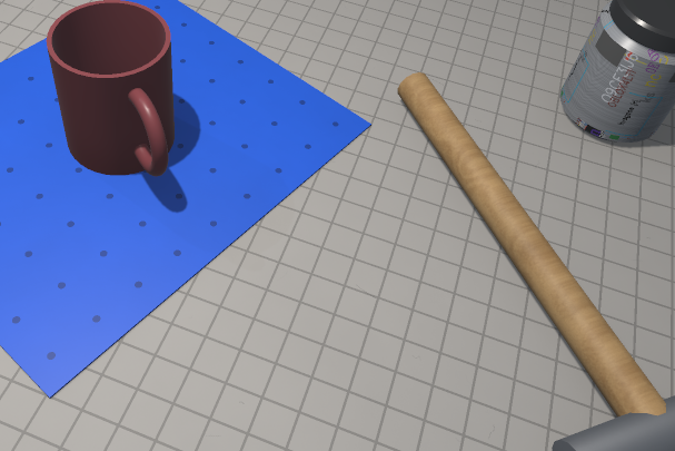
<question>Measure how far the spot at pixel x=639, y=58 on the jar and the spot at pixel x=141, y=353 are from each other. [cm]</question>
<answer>37 centimeters.</answer>
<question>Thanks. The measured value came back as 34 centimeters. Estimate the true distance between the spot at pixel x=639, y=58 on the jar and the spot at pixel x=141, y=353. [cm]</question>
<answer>34 centimeters.</answer>
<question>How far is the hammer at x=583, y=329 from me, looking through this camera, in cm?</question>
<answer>39 centimeters.</answer>
